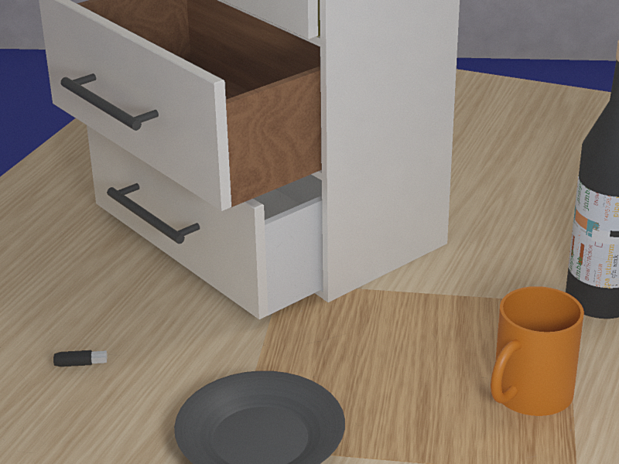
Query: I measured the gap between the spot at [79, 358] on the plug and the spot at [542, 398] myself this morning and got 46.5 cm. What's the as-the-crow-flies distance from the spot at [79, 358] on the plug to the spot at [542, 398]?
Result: 46.5 cm
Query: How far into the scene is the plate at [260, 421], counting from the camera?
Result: 118.5 cm
